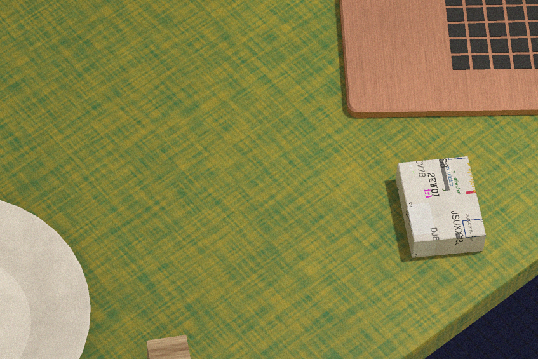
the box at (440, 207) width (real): 0.07 m.
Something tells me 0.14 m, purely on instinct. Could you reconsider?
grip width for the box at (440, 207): 0.07 m.
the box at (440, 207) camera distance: 1.9 m.
